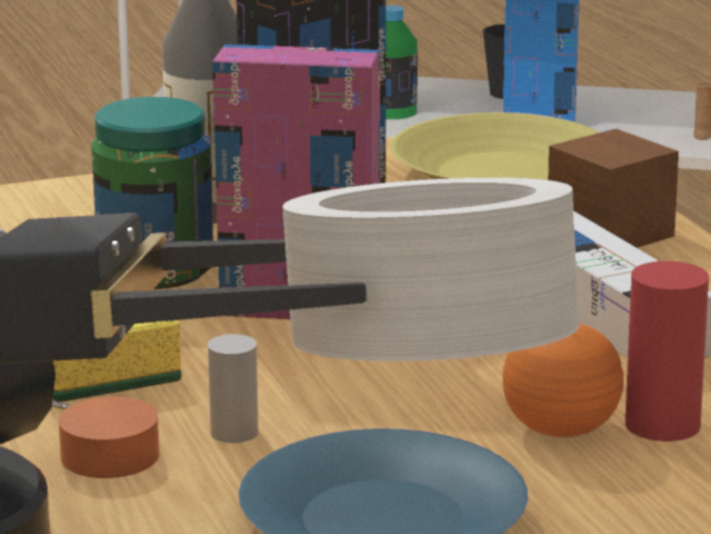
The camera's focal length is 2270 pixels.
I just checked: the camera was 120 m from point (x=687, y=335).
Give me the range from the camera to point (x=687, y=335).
Roughly 117.7 centimeters. The 120 m figure must have the wrong number or unit.
